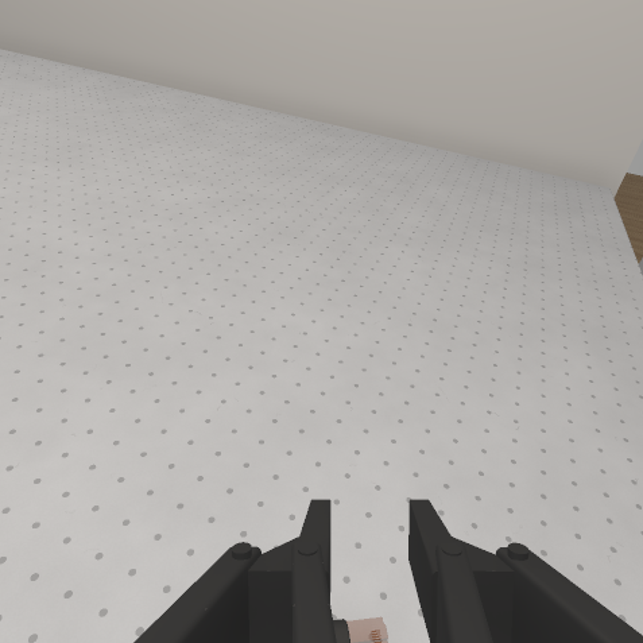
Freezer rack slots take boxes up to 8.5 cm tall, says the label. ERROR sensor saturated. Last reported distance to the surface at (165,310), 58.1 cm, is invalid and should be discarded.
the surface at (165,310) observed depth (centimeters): 35
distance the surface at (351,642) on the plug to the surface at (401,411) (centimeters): 13.7
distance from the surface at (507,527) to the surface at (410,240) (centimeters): 31.6
